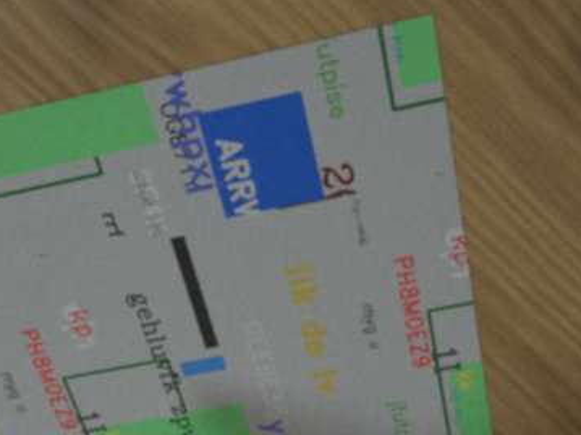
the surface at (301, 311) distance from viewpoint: 0.149 meters.
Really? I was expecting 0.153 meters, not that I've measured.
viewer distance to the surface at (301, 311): 0.149 meters.
